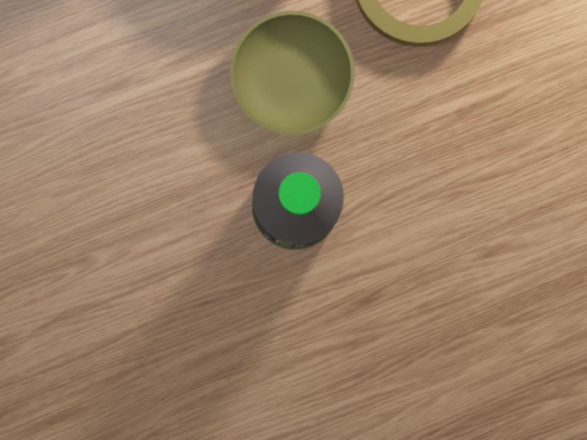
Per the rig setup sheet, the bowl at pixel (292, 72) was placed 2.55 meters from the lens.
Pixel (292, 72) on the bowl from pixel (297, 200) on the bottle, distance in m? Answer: 0.22
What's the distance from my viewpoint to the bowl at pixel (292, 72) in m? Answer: 2.55
